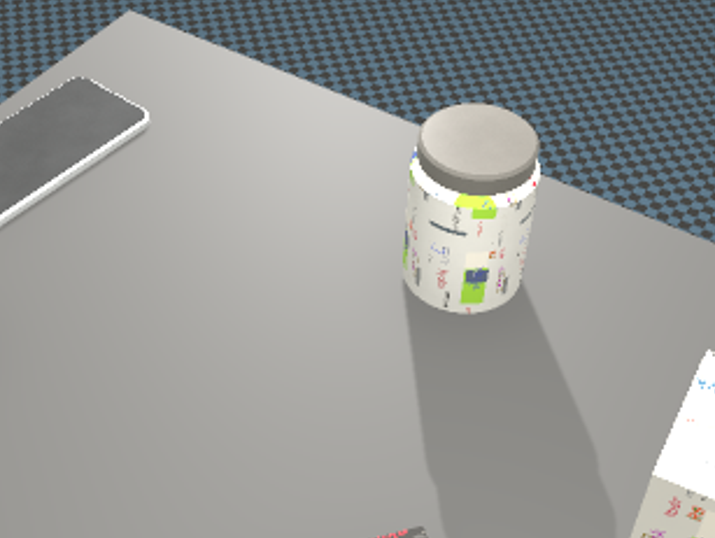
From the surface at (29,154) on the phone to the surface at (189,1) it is 1562 mm.
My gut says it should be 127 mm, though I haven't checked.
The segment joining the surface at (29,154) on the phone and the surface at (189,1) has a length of 1562 mm.
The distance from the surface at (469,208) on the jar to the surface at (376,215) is 136 mm.
